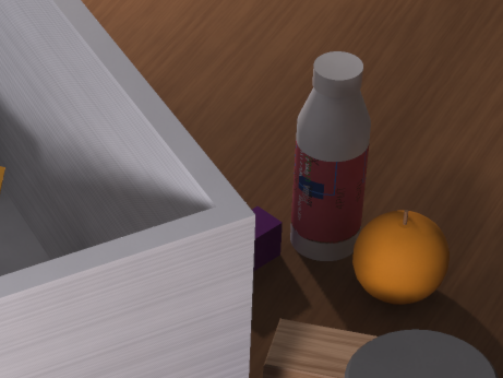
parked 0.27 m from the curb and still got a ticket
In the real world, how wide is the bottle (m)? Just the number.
0.04
